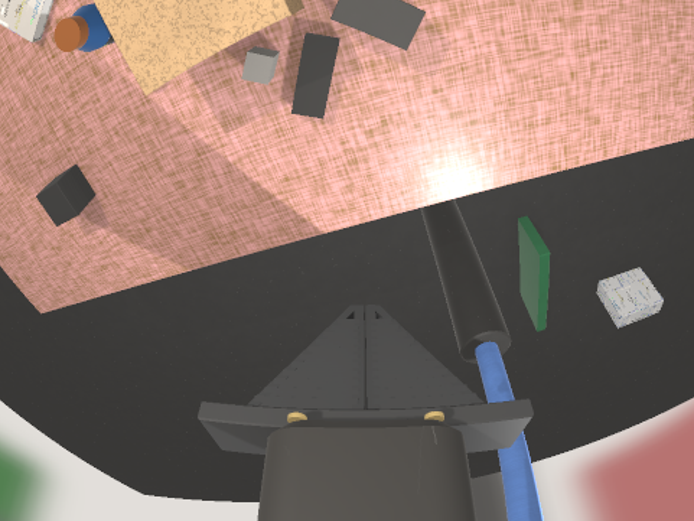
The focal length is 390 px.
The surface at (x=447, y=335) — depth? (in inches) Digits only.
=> 76.9
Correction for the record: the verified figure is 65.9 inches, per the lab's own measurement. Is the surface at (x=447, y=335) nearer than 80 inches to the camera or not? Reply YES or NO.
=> YES
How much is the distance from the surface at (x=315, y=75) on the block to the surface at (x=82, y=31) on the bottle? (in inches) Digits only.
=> 7.4
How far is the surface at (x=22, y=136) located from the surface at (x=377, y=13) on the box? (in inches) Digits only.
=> 16
